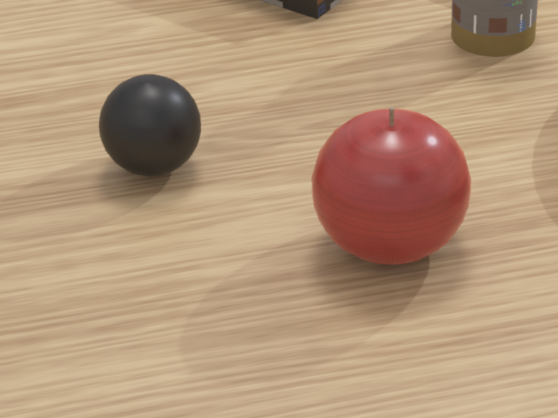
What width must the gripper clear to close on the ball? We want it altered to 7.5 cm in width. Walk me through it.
Depth: about 97.5 cm
Opposite edges: (99, 125), (200, 125)
Span in the image = 200 - 99 = 101 px
Focal length: about 1770 px
True span = depth * span in the image / focal length = 97.5 * 101 / 1770 = 5.6 cm
